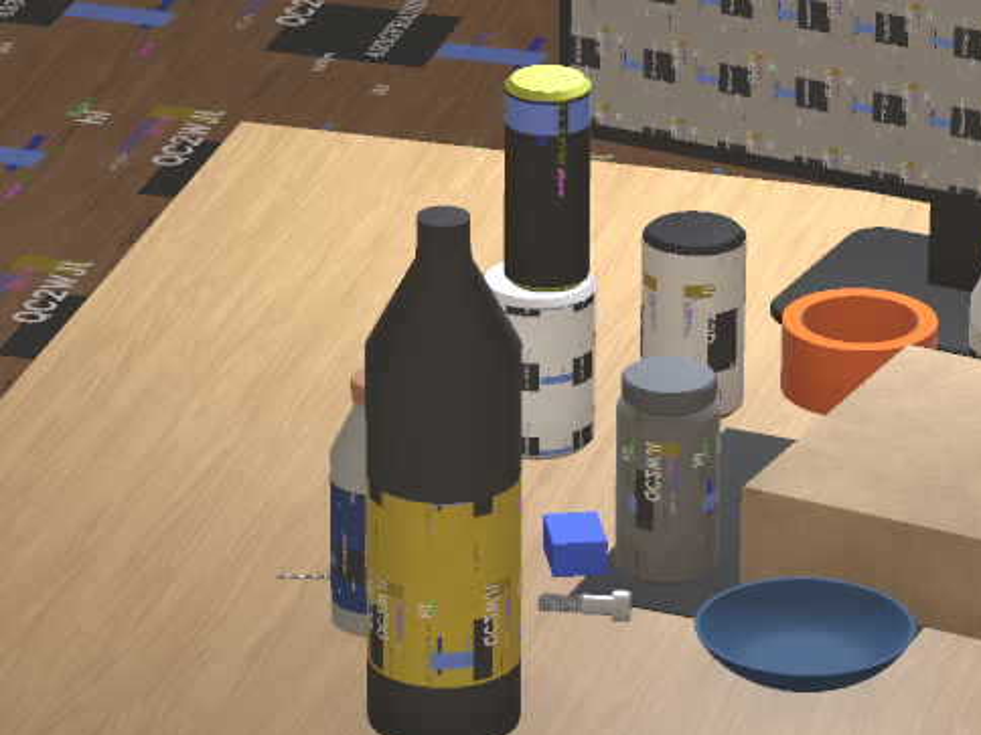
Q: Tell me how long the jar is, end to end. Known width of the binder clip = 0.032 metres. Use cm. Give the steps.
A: Distance from the camera ≈ 375.4 cm
Edge pixels: (665, 586), (669, 357)
Span in the image = sqrt((669 - 665)^2 + (586 - 357)^2) = 229 px
Focal length ≈ 6280 px
Actual span = distance from the camera * span in the image / focal length = 375.4 * 229 / 6280 = 13.7 cm
